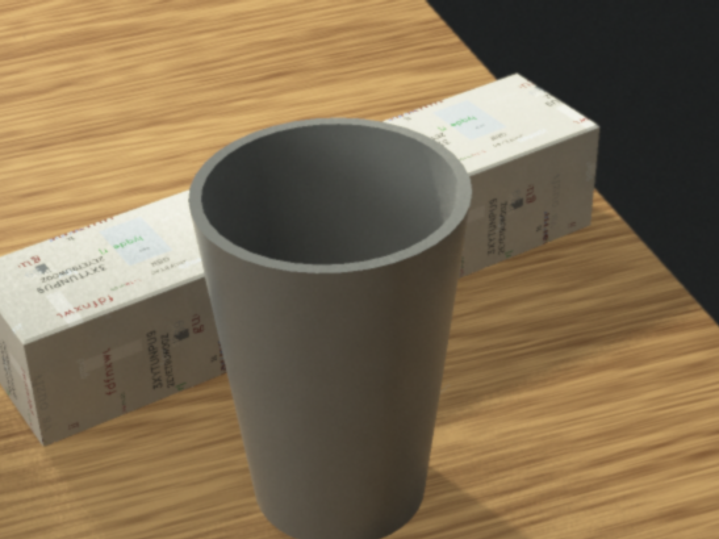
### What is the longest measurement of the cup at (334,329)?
4.2 inches.

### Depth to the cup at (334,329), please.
13.2 inches.

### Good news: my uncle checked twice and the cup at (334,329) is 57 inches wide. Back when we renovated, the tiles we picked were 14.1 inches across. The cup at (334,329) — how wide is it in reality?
I think there's been a mix-up: it looks like 2.2 inches, not 57 inches.

